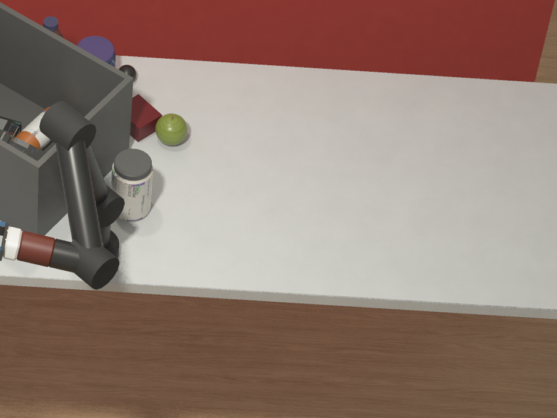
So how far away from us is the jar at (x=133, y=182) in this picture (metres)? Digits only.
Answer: 4.63
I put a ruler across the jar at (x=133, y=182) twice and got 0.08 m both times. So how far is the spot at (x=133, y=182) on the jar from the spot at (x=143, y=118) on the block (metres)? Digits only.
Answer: 0.26
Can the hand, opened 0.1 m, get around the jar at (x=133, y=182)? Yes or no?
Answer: Yes.
